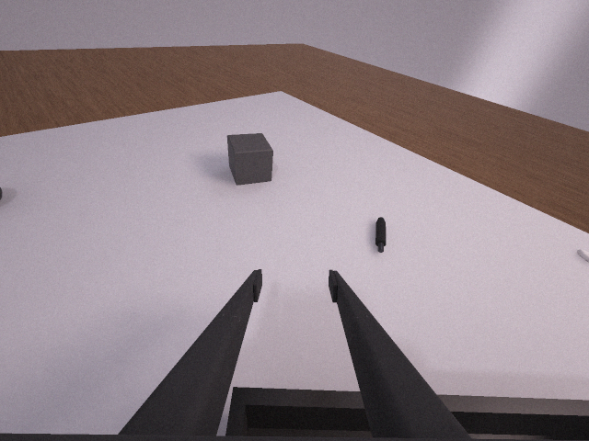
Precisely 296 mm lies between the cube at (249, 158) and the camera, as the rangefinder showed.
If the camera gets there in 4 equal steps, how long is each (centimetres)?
7.4 cm
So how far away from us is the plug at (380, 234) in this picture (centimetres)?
26.5 cm
